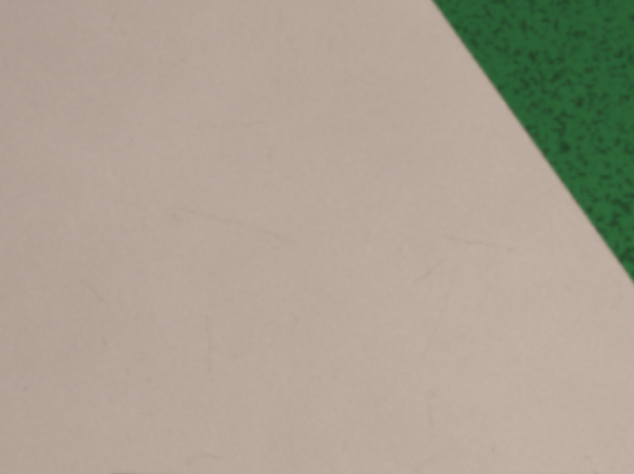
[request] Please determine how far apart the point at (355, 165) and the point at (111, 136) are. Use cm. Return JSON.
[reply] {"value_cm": 6.7}
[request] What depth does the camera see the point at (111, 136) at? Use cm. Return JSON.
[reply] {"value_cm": 19.8}
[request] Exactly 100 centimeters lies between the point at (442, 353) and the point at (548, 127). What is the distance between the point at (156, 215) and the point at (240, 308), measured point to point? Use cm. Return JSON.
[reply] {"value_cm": 3.3}
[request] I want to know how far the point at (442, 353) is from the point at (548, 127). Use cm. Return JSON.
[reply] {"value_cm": 100}
